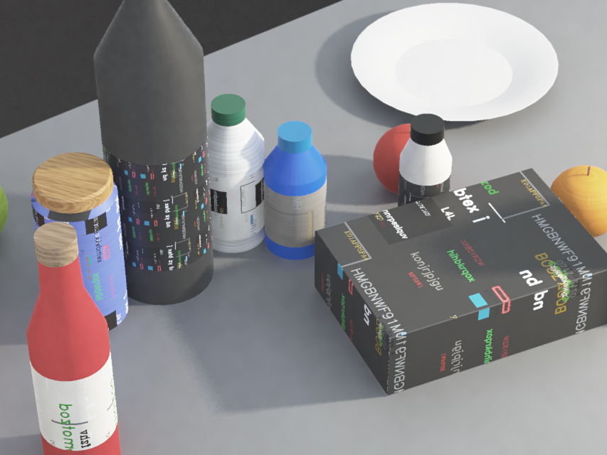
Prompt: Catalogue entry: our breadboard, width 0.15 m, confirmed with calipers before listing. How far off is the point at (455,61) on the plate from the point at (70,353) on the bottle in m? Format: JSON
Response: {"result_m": 0.67}

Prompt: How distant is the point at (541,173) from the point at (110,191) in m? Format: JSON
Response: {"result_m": 0.46}

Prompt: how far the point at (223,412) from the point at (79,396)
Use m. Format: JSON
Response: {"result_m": 0.16}

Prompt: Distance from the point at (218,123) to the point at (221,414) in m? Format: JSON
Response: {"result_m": 0.26}

